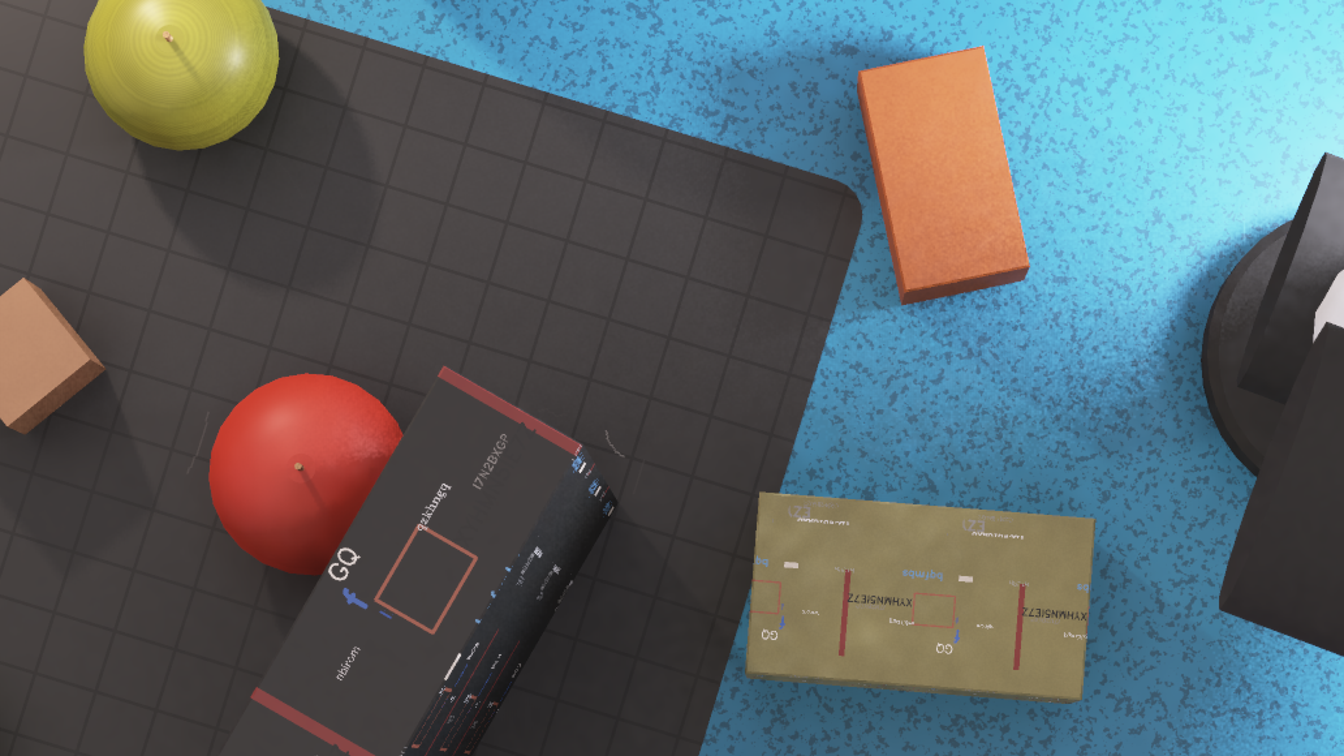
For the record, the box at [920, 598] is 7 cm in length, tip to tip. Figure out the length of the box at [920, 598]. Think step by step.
Physical size ≈ 7.0 cm (as stated)
Answer: 7.0 cm
